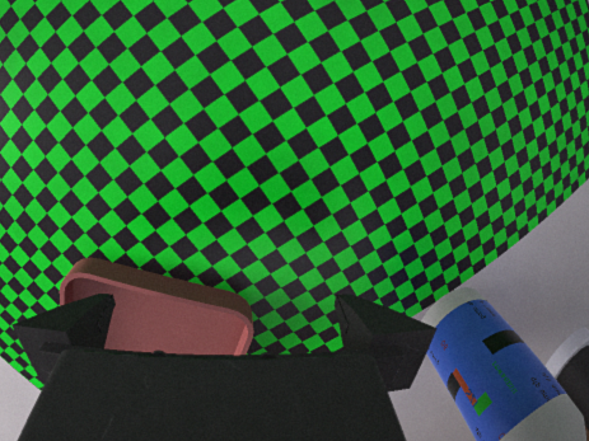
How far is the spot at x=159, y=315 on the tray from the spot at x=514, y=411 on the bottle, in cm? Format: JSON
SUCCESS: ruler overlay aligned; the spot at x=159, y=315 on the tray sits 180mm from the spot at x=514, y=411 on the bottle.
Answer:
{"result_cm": 18}
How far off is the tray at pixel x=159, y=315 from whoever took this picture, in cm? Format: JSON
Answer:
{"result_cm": 15.4}
